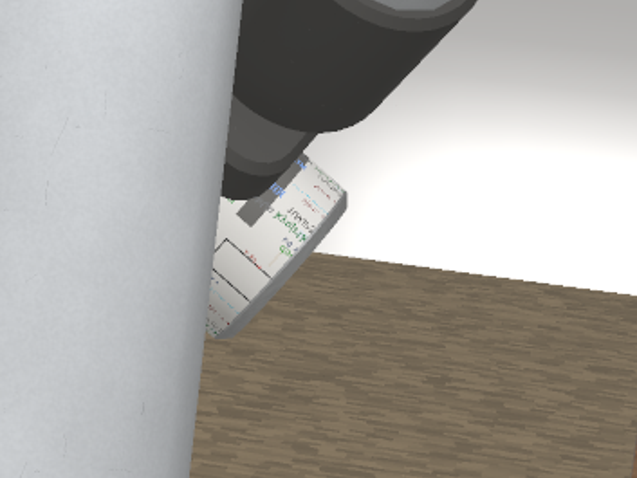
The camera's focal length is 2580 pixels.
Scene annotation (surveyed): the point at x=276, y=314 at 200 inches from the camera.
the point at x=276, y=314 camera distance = 200 inches
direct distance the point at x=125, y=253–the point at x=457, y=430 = 159 inches
